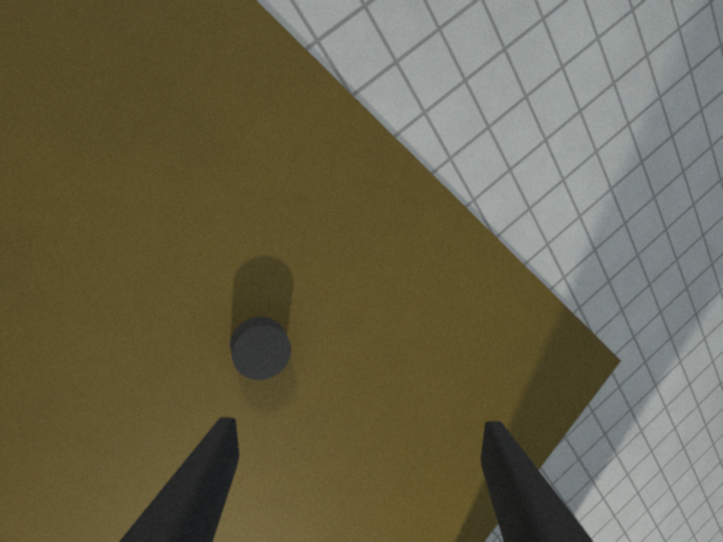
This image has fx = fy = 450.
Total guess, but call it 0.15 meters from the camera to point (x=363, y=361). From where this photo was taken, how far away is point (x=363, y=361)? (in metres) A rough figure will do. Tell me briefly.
0.23 meters, roughly.
